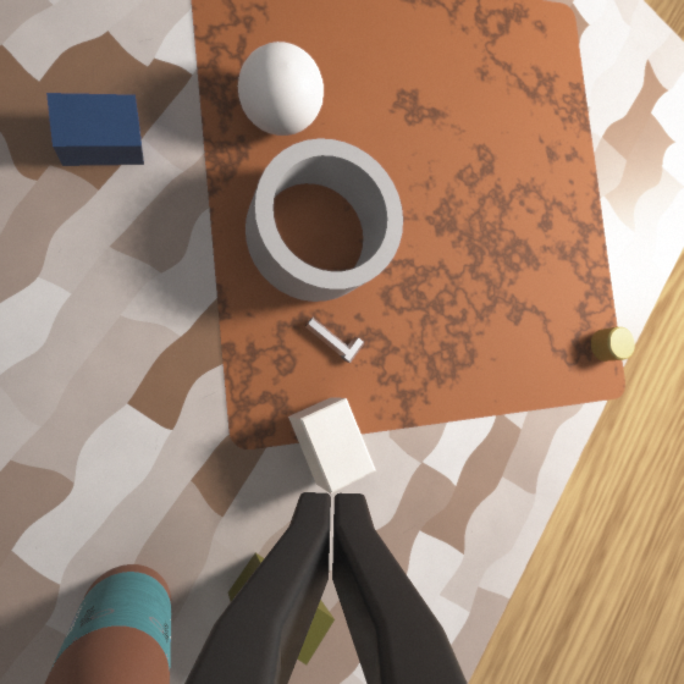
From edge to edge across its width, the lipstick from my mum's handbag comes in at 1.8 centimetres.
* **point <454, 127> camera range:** 42.9 centimetres
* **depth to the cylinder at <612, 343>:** 42.9 centimetres
